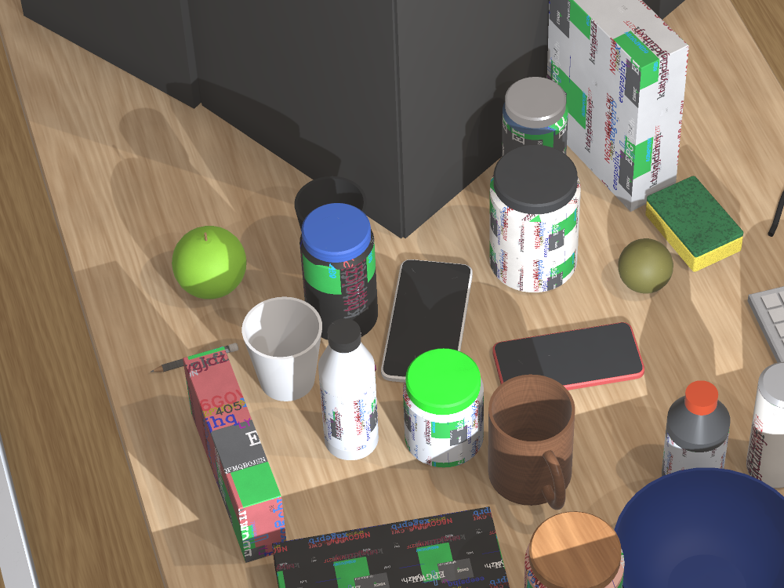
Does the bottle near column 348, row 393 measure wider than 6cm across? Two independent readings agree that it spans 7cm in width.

Yes

